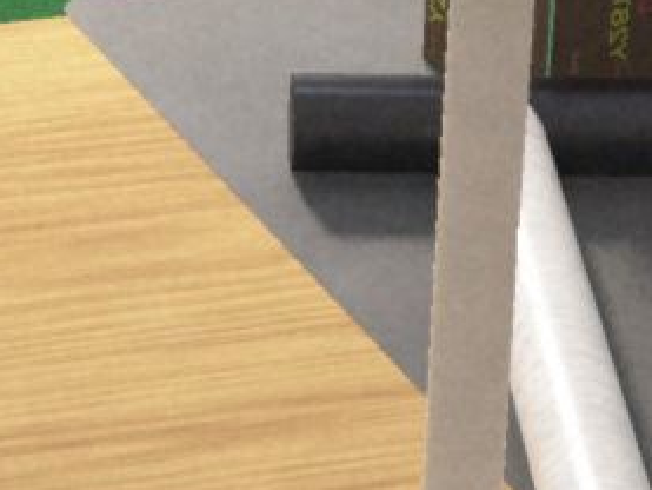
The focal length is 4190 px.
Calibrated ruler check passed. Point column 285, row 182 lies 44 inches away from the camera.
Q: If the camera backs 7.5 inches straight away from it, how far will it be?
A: 51.5 inches.
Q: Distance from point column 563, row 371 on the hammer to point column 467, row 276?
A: 8.8 inches.
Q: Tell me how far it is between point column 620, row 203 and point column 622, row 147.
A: 0.6 inches.
